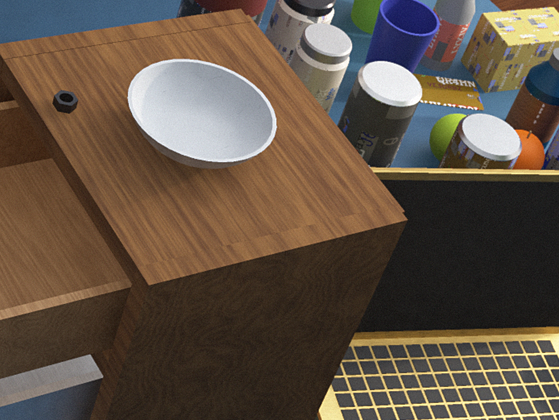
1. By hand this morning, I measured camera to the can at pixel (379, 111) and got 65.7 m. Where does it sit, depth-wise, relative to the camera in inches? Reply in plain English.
That 65.7 m doesn't fit this picture. I'd estimate 65.7 inches.
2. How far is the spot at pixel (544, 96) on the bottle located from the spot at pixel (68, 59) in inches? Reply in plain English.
They're about 29.5 inches apart.
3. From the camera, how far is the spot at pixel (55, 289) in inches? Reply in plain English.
About 46.2 inches from the camera.
